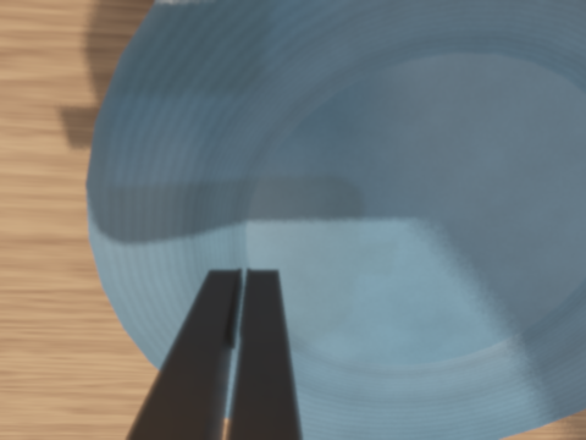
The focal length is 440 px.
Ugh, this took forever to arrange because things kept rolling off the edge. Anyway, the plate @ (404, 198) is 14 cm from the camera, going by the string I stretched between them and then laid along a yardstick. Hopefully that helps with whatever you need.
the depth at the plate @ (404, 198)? 14 cm
